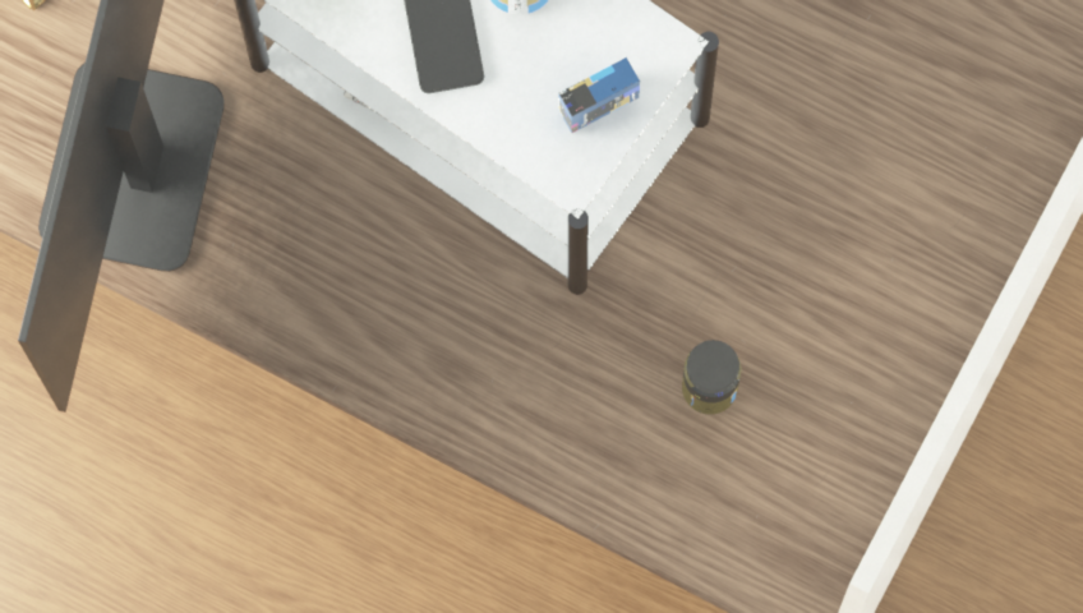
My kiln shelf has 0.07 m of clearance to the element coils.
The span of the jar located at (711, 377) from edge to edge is 0.06 m.
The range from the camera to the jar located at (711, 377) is 4.8 m.
